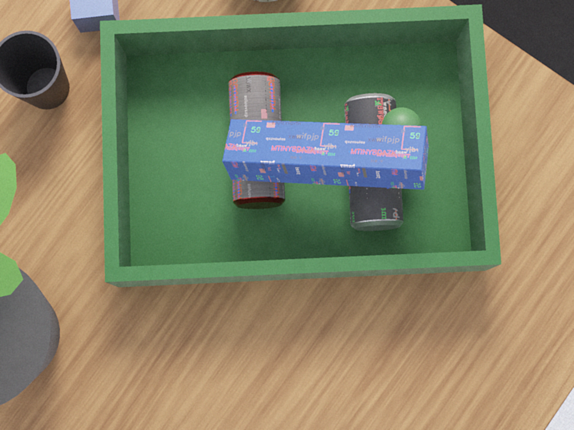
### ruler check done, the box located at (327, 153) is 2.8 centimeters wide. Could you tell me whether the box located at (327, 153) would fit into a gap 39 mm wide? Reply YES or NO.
YES

